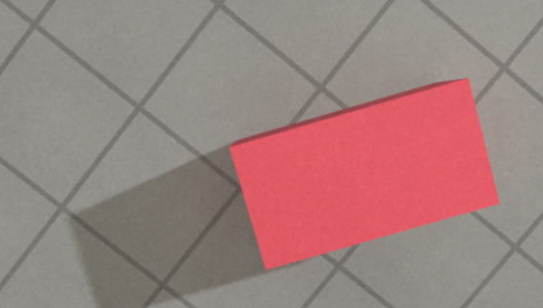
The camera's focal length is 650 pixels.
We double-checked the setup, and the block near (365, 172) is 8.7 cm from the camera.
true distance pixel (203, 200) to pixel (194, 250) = 0.8 cm
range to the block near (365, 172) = 8.7 cm
